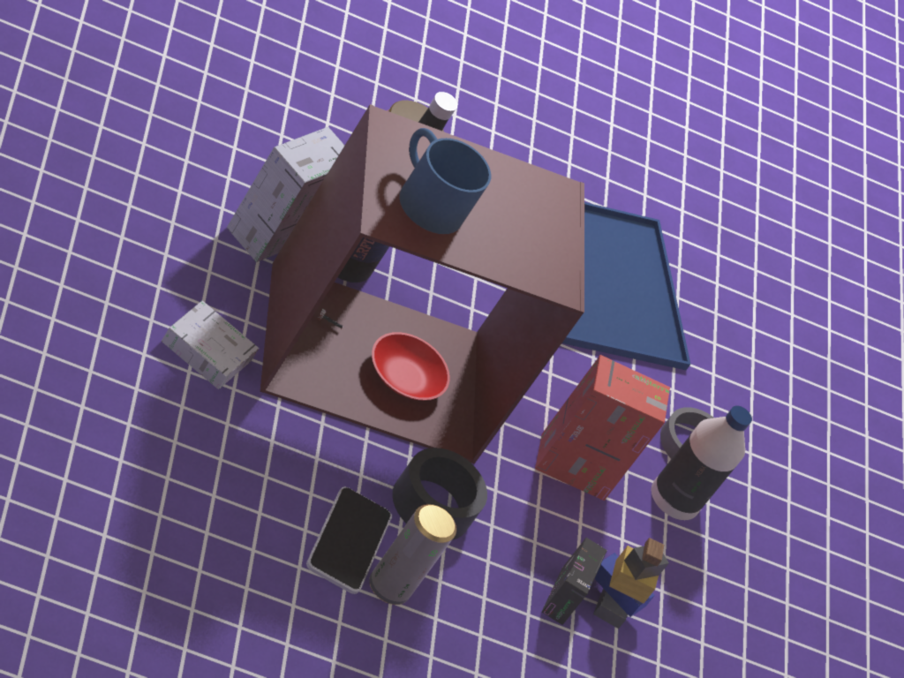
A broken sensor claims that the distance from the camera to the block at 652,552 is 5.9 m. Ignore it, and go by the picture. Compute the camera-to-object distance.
3.88 m.
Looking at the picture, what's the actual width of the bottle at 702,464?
0.07 m.
